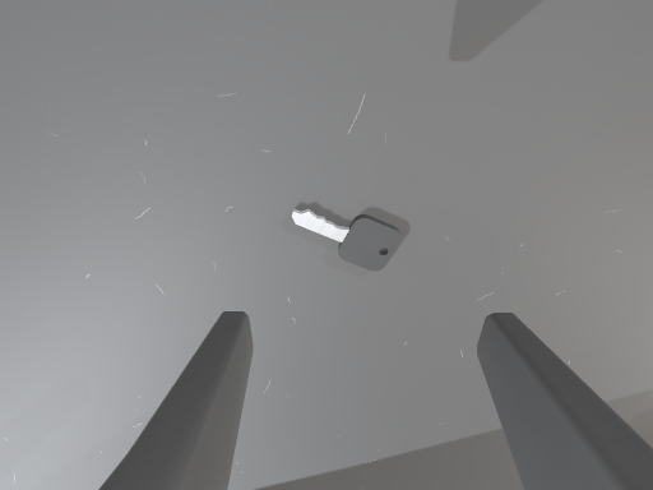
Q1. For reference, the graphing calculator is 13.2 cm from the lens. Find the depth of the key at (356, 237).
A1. Depth: 15.1 cm.

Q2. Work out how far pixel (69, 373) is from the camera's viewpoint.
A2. 20.3 cm.

